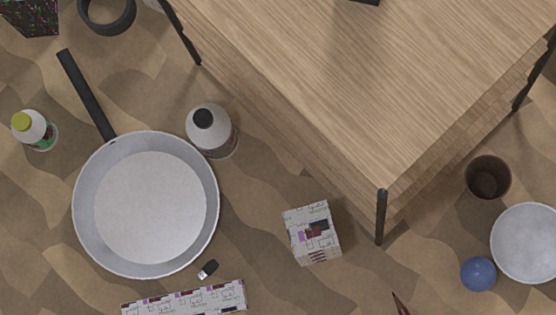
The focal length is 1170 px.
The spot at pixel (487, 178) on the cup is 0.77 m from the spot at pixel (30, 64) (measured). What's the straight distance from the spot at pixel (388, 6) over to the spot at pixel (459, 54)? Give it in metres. 0.1 m
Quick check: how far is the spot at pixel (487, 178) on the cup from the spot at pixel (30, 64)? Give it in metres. 0.77 m
